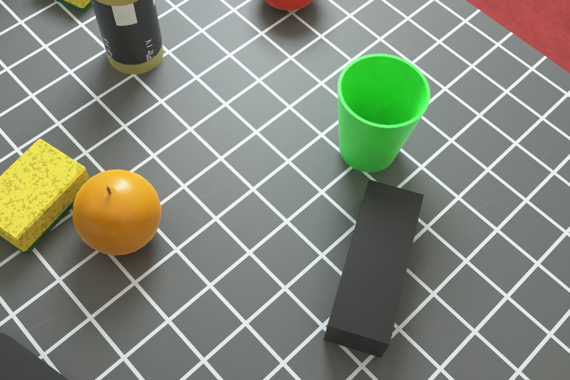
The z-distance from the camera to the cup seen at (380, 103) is 62cm.
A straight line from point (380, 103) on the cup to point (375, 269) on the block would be 18cm long.
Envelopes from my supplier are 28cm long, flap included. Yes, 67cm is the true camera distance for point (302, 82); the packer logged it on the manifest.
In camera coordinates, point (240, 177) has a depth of 61cm.
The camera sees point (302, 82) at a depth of 67cm.
